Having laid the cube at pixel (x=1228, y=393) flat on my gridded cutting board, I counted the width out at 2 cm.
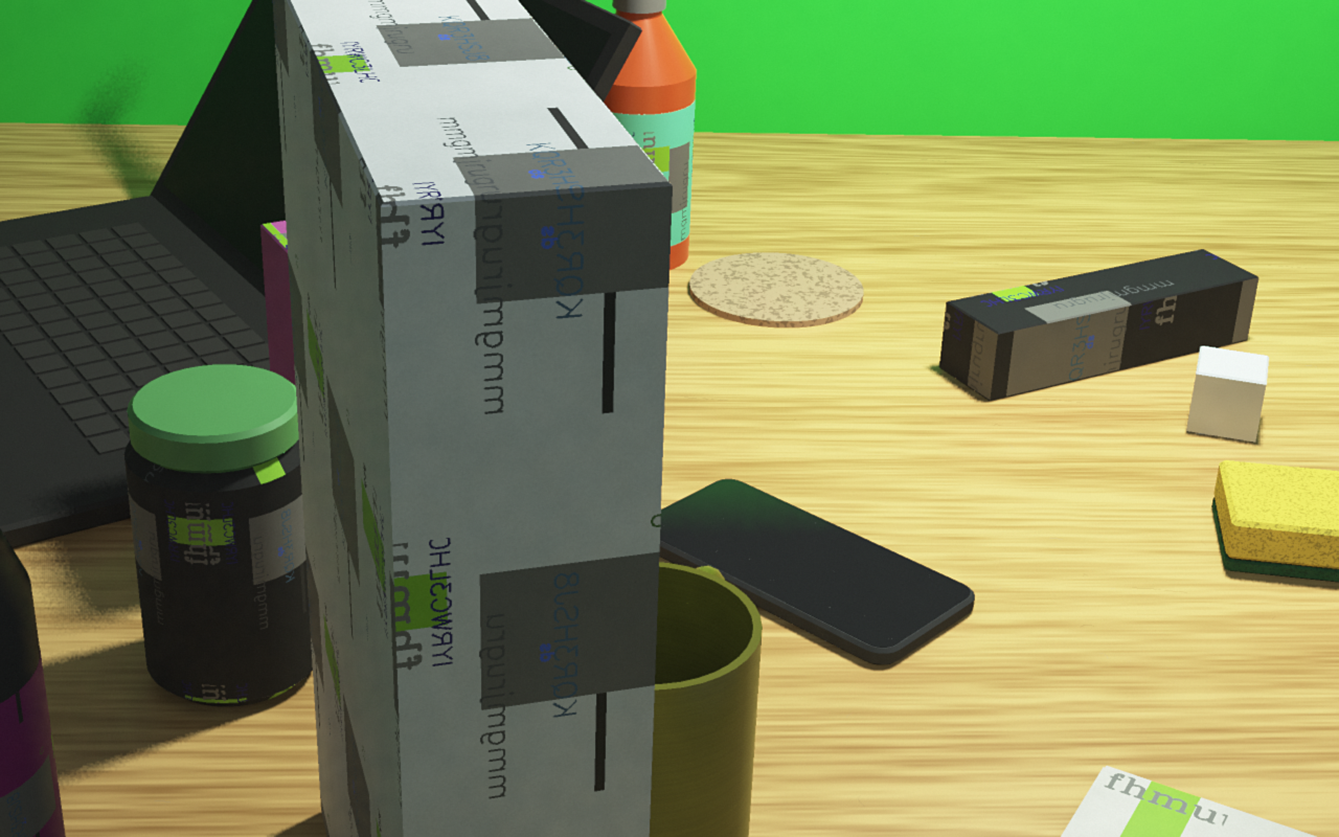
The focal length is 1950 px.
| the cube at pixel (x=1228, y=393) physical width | 2 cm |
